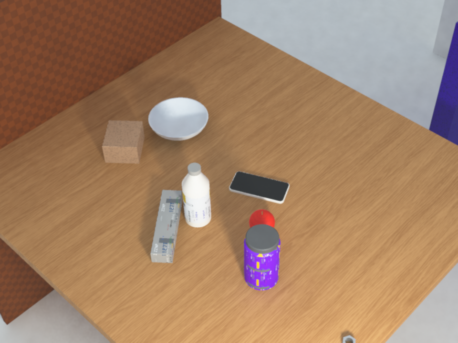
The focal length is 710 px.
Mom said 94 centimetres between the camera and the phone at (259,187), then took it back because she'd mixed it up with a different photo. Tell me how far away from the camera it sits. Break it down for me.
Physical size ≈ 14.2 cm
Opposite edges: (232, 180), (286, 193)
Size in the image = √((286 - 232)² + (193 - 180)²) = 56 px
Depth = focal length × physical size / size in the image = 710 × 14.2 / 56 = 180.0 cm
